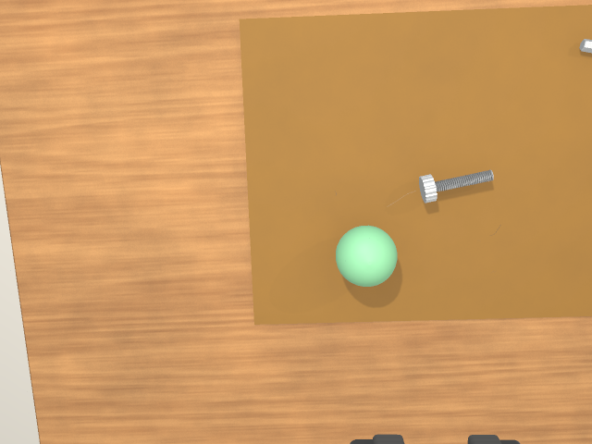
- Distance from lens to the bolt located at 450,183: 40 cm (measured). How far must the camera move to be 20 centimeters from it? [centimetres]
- 20 centimeters
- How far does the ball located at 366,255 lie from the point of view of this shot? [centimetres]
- around 37.8 centimeters
